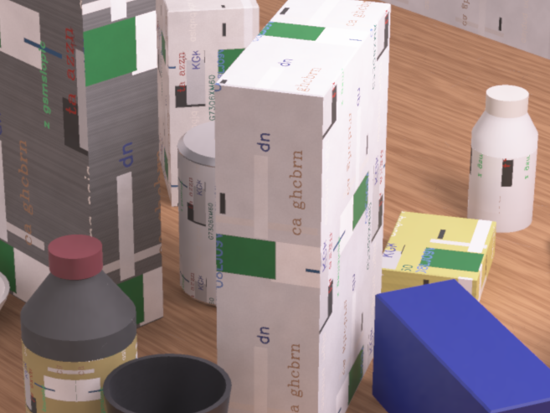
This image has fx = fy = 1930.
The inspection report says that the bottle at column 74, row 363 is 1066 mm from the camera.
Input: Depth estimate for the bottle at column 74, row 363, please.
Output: 1066 mm
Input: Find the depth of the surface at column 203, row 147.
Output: 1261 mm
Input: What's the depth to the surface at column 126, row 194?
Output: 1220 mm
